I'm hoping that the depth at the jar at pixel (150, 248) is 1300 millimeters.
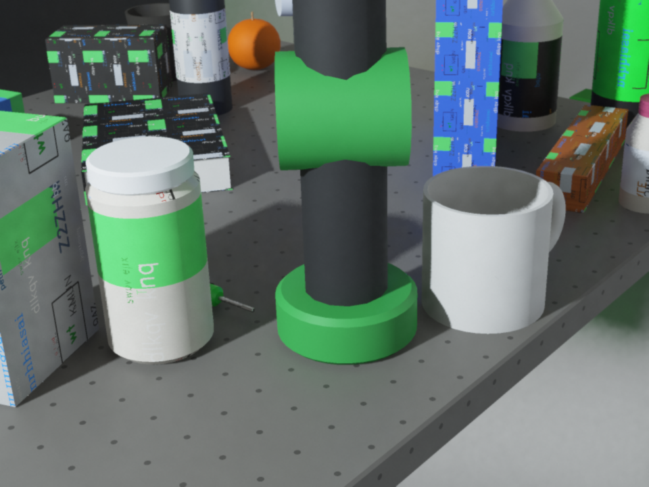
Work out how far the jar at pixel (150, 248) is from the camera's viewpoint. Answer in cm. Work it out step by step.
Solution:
Real size ≈ 14.8 cm
Edge pixels: (137, 137), (162, 363)
Size in pixels = √((162 - 137)² + (363 - 137)²) = 227 px
Focal length ≈ 990 px
Depth = focal length × real size / size in pixels = 990 × 14.8 / 227 = 64.5 cm
